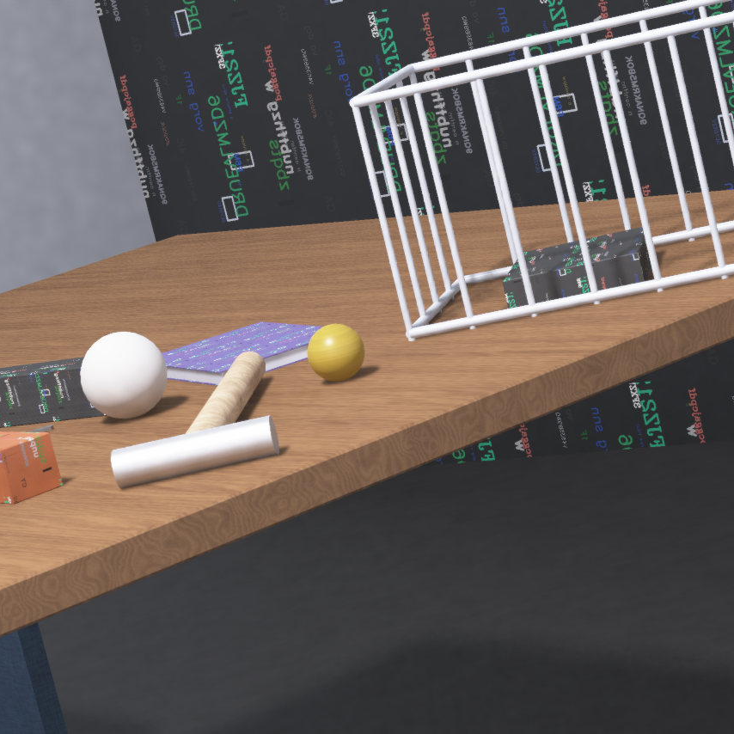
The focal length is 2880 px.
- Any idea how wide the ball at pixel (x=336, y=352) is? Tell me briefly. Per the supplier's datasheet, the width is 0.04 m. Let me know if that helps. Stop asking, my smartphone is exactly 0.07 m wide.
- 0.04 m
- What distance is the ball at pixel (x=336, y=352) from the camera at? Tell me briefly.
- 2.05 m.
